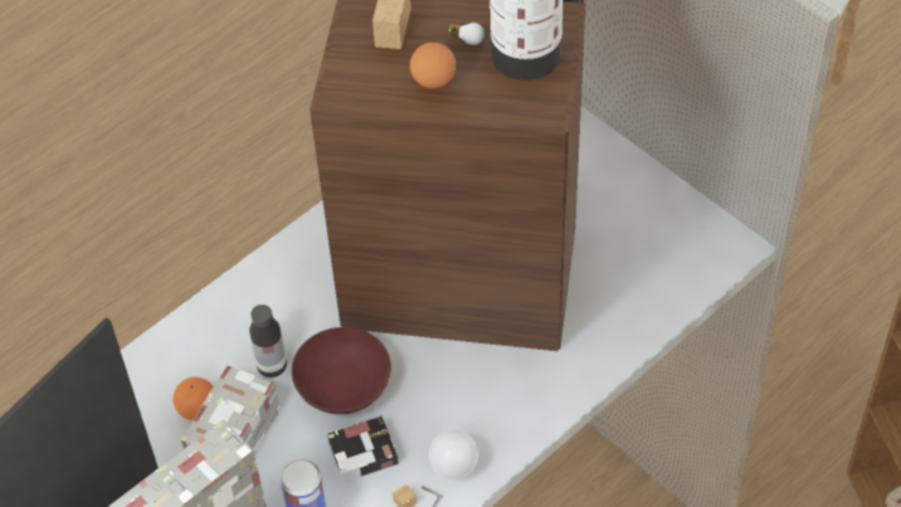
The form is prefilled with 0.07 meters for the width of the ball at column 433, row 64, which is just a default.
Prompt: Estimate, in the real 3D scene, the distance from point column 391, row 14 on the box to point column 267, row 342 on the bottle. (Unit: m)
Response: Around 0.52 meters, point to point.

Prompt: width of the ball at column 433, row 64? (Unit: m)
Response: It's about 0.05 meters across.

